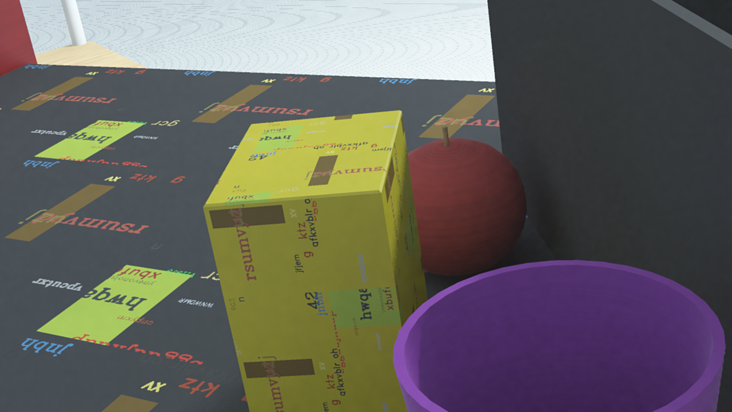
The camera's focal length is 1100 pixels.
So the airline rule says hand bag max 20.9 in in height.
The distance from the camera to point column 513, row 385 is 13.6 in.
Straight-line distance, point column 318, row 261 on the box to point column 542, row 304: 3.3 in.
